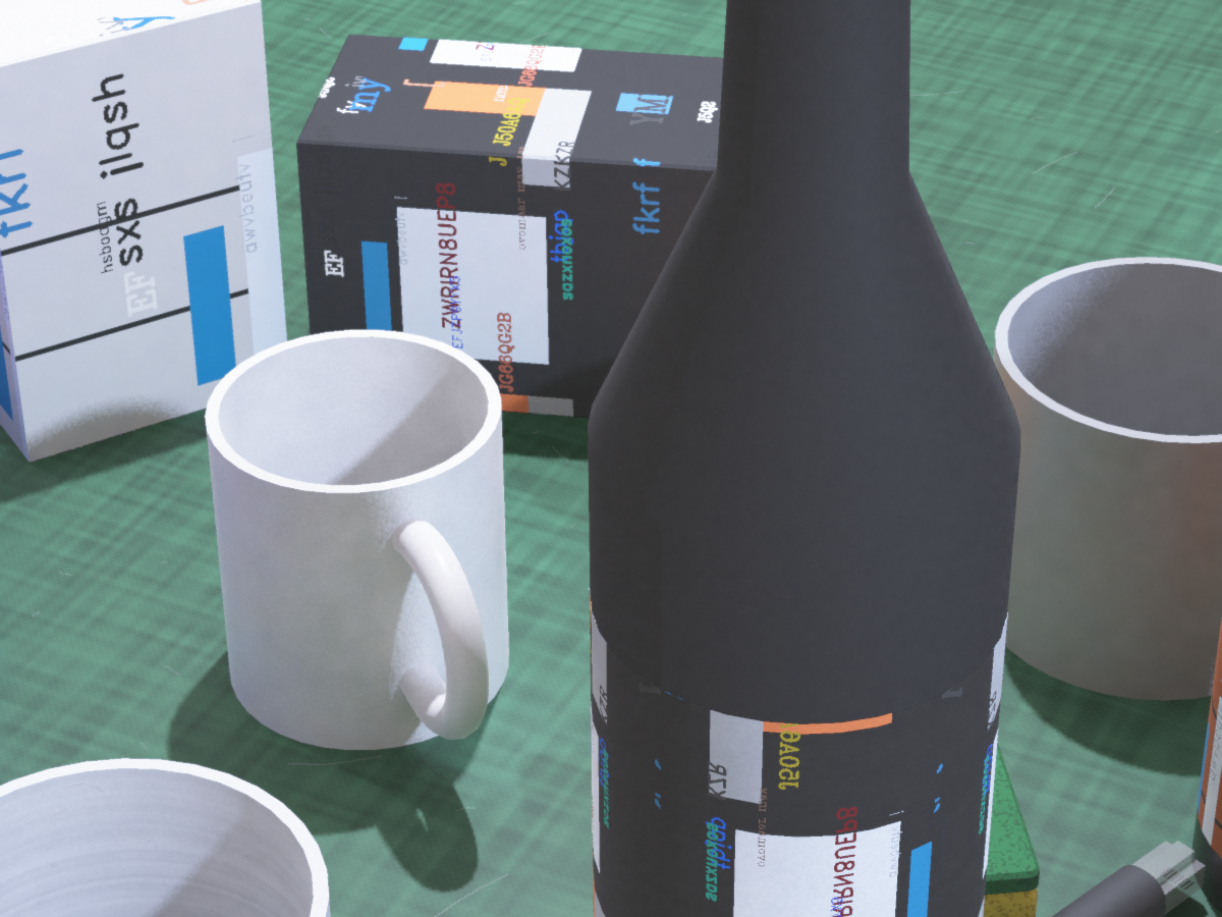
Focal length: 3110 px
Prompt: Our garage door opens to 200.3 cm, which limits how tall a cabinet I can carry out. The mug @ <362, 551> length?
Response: about 10.4 cm

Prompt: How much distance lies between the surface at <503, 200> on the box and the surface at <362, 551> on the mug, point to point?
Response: about 15.2 cm

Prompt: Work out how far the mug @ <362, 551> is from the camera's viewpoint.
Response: about 73.1 cm

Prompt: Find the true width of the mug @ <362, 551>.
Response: about 6.9 cm

